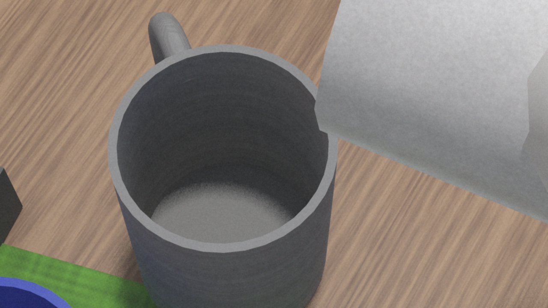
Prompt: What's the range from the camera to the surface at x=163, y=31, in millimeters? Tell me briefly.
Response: About 419 millimetres from the camera.

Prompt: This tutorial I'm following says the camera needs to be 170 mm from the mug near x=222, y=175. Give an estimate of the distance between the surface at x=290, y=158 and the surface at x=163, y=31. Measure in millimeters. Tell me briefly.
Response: Close to 73 millimetres.

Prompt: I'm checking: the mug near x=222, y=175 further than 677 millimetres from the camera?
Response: no

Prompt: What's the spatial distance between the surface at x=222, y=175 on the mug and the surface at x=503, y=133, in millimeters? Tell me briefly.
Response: That's roughly 284 millimetres.

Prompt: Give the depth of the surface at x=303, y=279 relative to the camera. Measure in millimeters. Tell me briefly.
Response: The depth is 430 millimetres.

